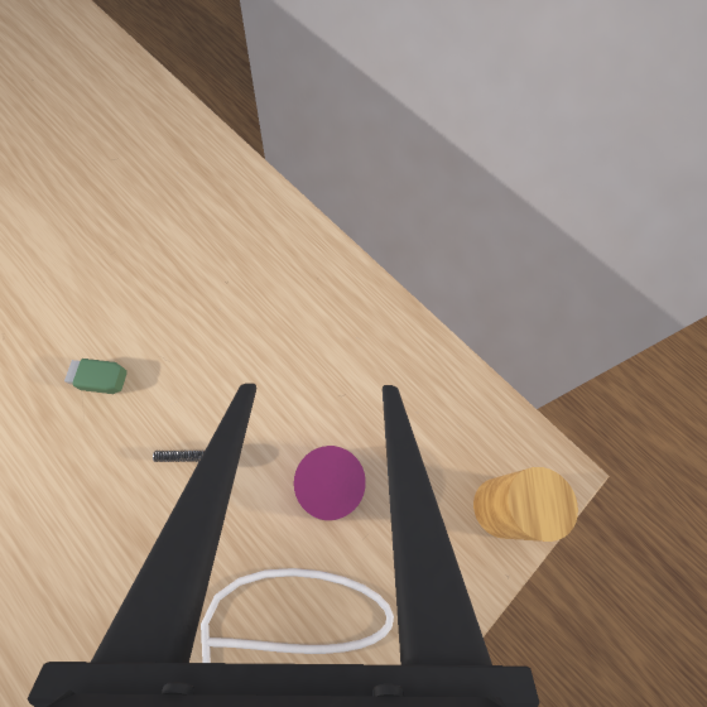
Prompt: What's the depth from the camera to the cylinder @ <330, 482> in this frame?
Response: 35.3 cm

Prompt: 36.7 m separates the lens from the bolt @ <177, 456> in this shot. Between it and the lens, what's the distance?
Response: 36.7 m can't be right. It looks like about 36.7 cm.

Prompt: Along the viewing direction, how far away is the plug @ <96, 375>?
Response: 38.2 cm

